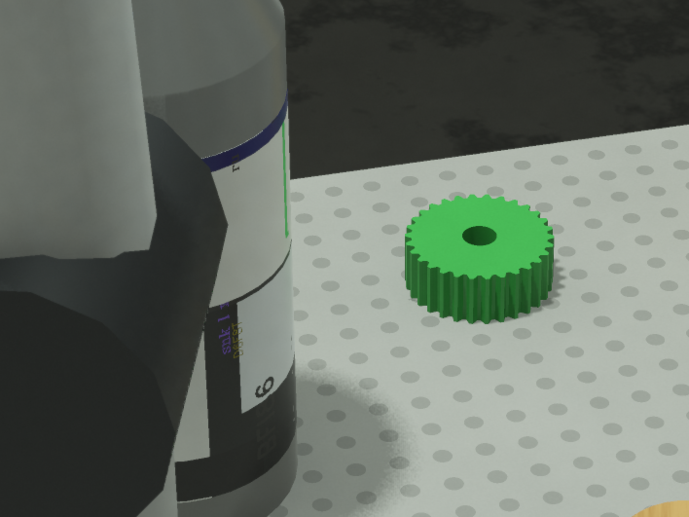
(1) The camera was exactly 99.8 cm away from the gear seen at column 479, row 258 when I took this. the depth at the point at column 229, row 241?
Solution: 84.9 cm
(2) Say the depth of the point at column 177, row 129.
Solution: 82 cm
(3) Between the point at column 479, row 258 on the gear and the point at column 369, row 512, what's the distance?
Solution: 11.9 cm
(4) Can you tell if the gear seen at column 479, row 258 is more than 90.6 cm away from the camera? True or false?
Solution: true
